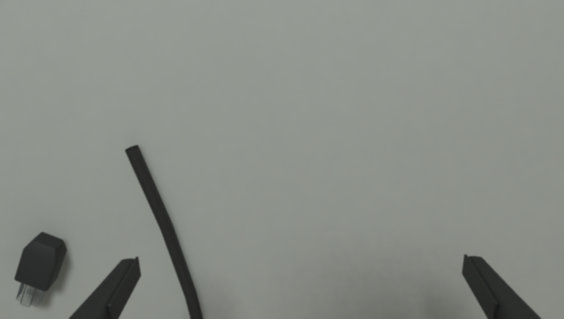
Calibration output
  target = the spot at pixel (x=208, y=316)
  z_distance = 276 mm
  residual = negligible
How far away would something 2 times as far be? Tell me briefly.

That would be 552 mm.

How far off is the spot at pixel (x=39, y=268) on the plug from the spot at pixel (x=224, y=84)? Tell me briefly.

I get 139 mm.

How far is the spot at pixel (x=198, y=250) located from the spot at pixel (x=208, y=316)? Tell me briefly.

I get 44 mm.

